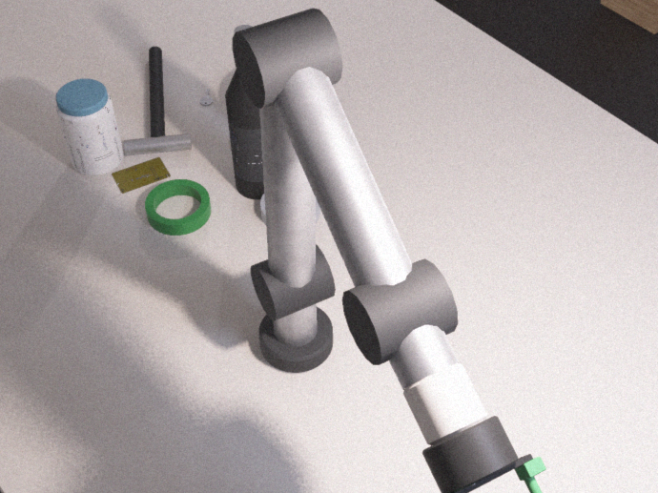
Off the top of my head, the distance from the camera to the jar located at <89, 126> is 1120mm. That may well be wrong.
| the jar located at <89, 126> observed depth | 1529mm |
